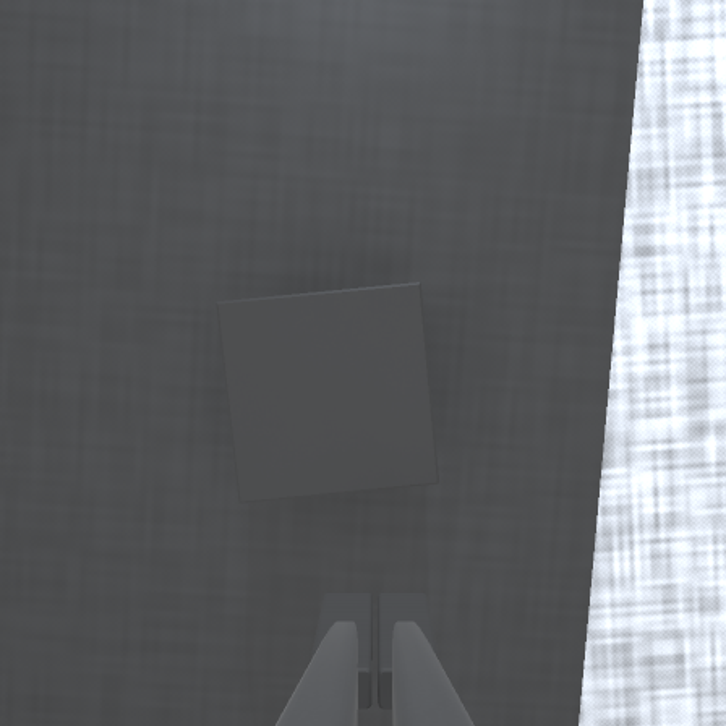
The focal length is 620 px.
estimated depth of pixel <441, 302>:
0.205 m.
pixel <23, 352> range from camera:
0.208 m.
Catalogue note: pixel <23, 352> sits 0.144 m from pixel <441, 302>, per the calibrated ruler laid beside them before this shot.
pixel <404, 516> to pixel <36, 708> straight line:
0.148 m.
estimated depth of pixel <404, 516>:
0.215 m.
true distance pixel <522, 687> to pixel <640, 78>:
0.216 m.
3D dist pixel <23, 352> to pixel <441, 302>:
0.144 m.
